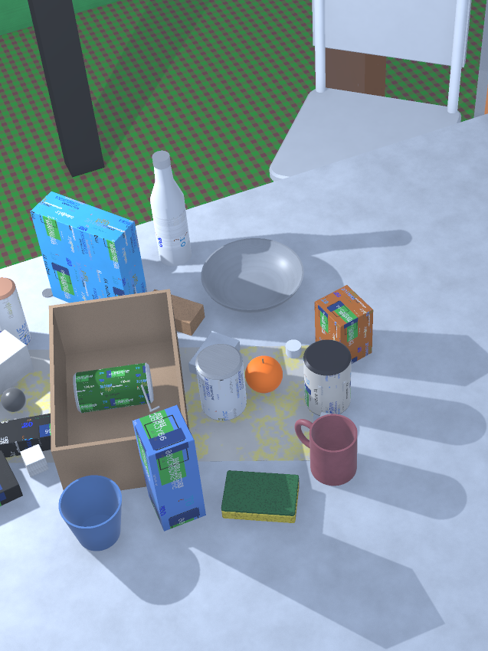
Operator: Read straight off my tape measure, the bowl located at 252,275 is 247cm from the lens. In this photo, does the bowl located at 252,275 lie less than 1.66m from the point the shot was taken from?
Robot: no
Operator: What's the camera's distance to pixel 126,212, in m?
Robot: 4.39
